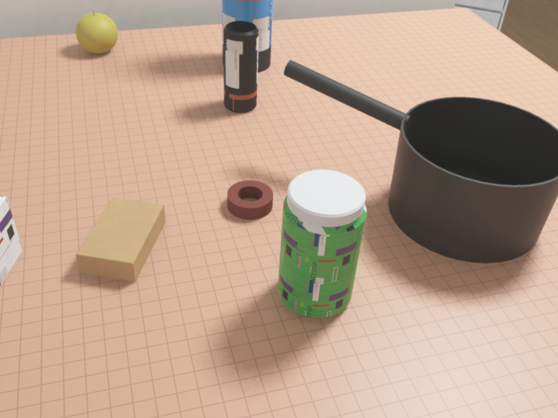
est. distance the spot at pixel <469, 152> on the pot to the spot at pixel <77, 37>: 0.71 metres
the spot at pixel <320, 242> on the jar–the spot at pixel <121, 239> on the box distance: 0.24 metres
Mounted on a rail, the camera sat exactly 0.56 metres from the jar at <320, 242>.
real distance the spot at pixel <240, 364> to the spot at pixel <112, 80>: 0.63 metres
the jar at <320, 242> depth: 0.56 metres
